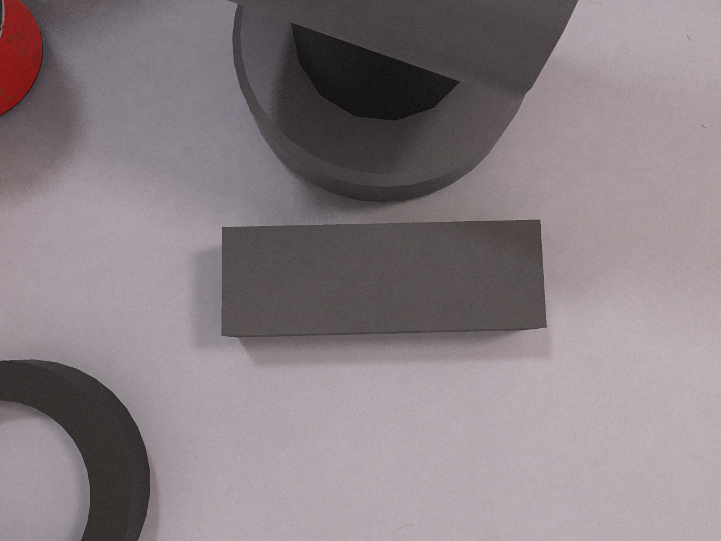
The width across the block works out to 4.2 cm.
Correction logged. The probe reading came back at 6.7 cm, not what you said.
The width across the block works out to 6.7 cm.
